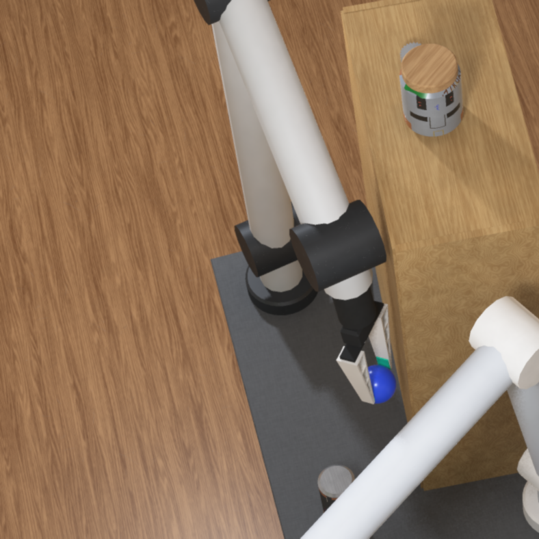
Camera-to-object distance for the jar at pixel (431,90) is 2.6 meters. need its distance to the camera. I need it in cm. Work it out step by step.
Distance from the camera = 260.0 cm (your figure)
There's nothing to calculate: the depth is 260.0 cm.
